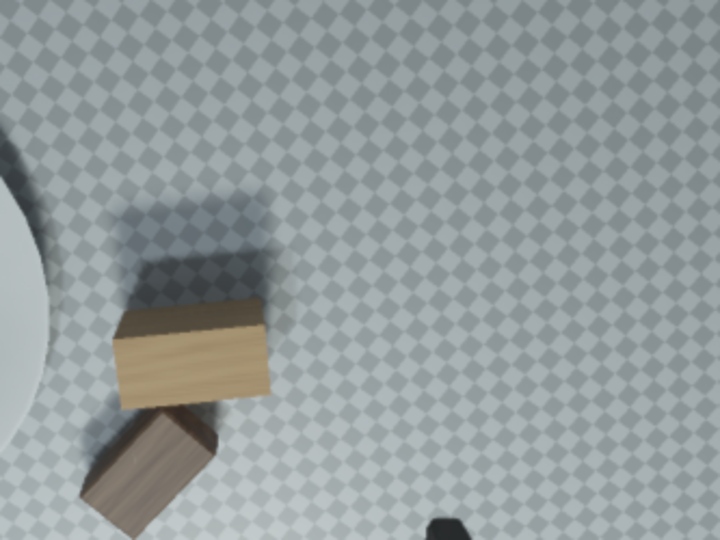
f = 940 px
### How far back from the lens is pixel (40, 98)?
16.6 inches.

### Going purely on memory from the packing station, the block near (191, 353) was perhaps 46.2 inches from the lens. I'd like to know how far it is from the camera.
15.9 inches.

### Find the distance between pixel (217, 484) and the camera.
18.6 inches.

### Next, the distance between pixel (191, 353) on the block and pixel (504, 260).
6.4 inches.

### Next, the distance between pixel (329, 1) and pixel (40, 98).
5.5 inches.

